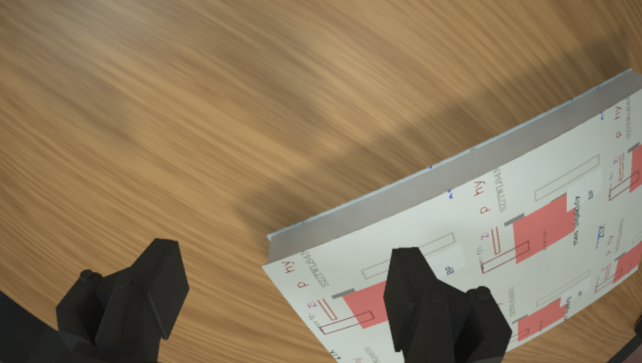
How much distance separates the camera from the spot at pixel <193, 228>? The z-distance from the camera to the spot at pixel <193, 228> is 16.3 cm.
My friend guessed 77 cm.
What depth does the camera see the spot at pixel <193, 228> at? The spot at pixel <193, 228> sits 16.3 cm from the camera.
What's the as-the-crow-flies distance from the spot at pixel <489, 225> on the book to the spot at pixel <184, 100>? From the spot at pixel <489, 225> on the book to the spot at pixel <184, 100> it is 14.8 cm.
